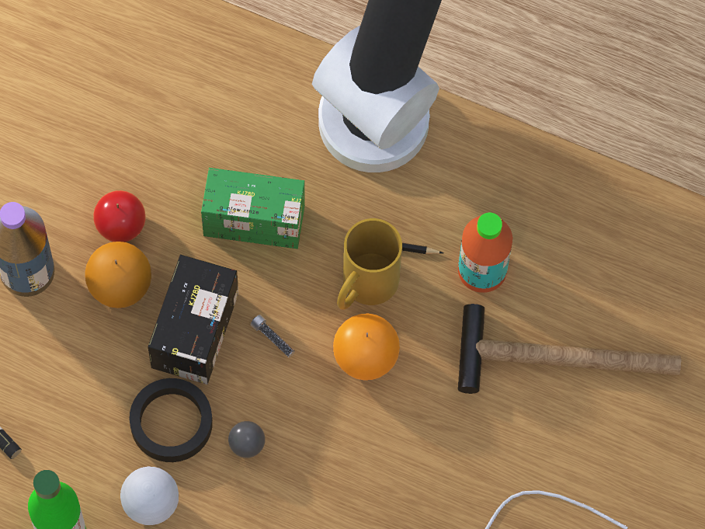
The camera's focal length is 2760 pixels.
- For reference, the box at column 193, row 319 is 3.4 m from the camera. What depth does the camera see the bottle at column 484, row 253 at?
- Approximately 3.4 m
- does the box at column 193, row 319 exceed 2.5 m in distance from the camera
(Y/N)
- Y
